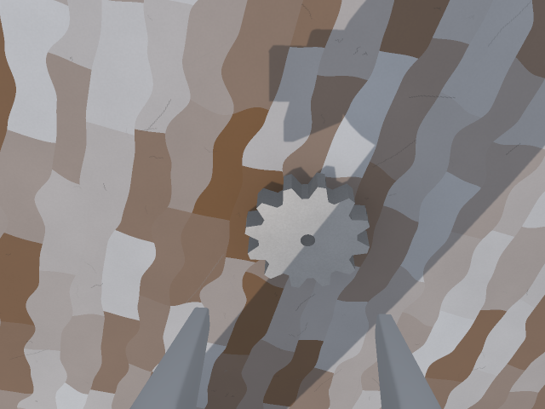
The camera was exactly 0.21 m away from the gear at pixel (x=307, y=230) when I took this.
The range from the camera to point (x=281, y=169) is 0.21 m.
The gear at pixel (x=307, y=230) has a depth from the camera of 0.21 m.
